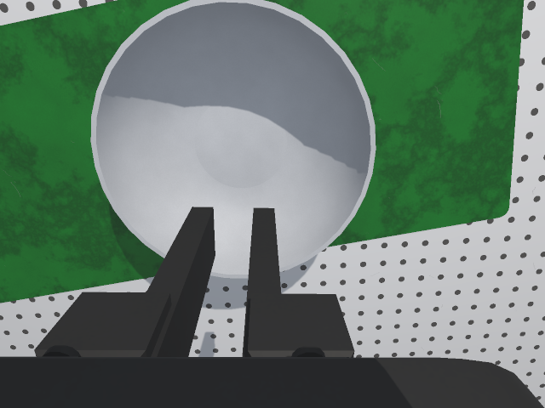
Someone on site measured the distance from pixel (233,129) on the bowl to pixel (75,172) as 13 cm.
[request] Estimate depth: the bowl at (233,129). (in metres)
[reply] 0.243 meters.
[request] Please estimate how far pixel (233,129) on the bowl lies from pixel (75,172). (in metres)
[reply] It comes to 0.13 meters.
